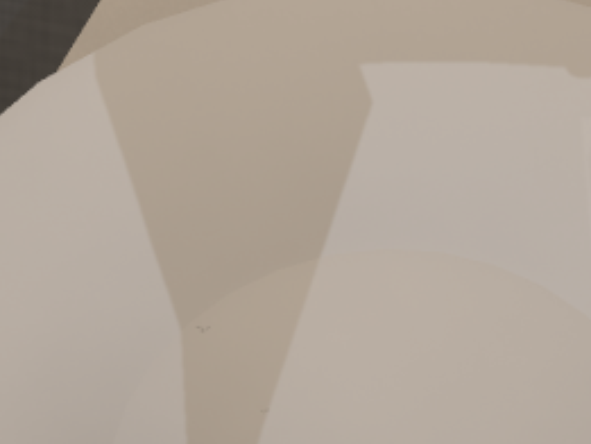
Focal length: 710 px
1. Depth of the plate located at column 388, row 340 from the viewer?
13.2cm.
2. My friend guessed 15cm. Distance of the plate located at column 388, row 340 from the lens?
13.2cm.
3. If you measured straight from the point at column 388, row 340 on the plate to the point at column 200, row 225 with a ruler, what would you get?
4.1cm.
